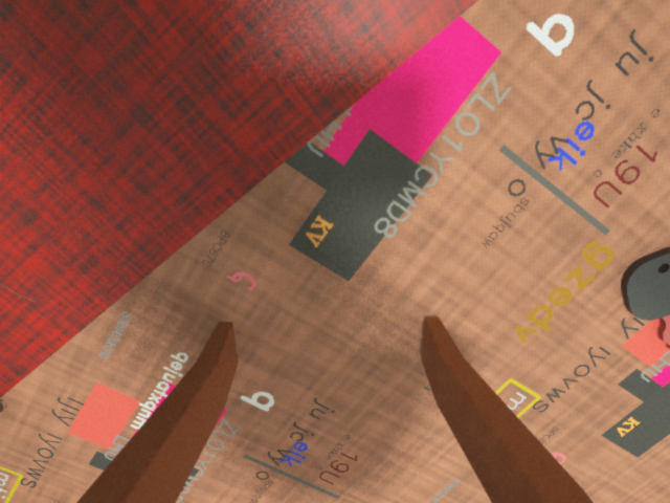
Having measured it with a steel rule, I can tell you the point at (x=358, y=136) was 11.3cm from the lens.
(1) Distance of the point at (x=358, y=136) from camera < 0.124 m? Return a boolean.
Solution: true
